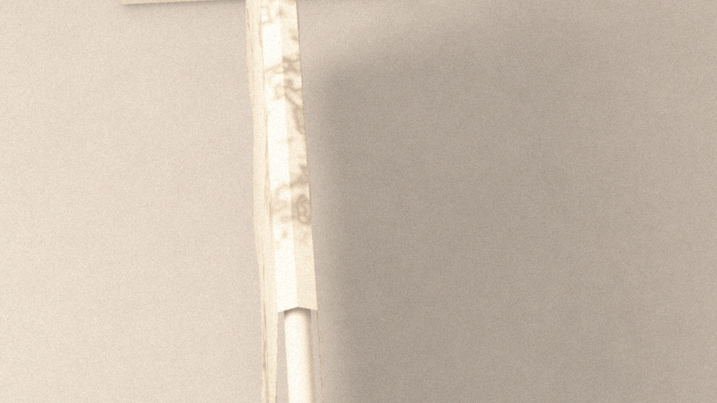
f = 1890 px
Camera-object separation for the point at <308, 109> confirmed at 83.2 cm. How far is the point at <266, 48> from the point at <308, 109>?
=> 26.3 cm
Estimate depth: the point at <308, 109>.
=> 83.2 cm
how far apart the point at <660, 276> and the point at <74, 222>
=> 24.5 cm
